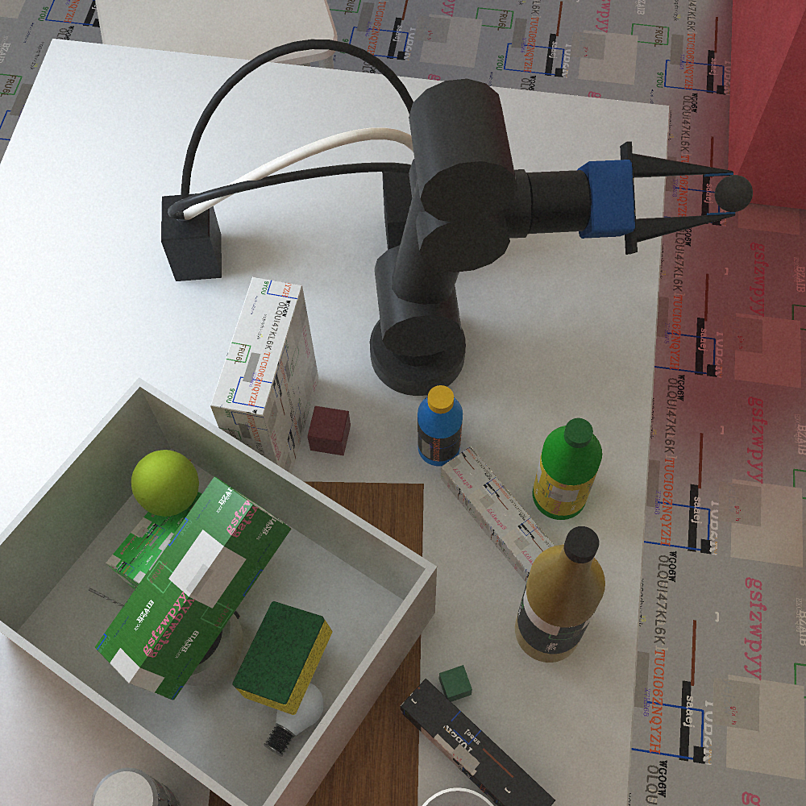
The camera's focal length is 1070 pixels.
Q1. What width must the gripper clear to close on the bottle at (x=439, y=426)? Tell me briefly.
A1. Roughly 51 mm.

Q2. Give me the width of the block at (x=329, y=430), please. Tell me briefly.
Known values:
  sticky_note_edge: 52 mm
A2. 49 mm or so.

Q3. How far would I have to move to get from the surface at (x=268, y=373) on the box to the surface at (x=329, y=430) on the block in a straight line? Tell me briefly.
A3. Close to 183 mm.

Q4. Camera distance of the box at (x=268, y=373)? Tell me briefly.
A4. The depth is 1150 mm.

